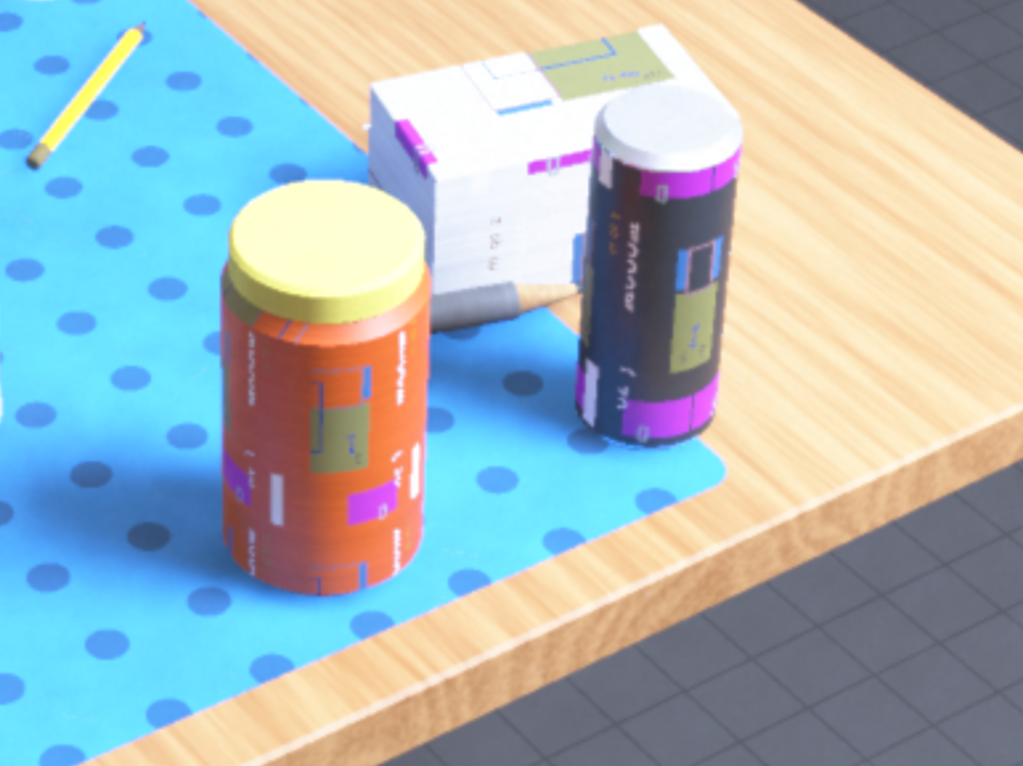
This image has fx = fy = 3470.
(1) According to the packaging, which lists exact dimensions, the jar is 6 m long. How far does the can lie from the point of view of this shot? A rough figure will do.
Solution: It's 49 in away.
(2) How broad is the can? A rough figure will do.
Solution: About 2 in across.
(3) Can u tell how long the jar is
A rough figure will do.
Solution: 6 m can't be right. It looks like about 6 in.
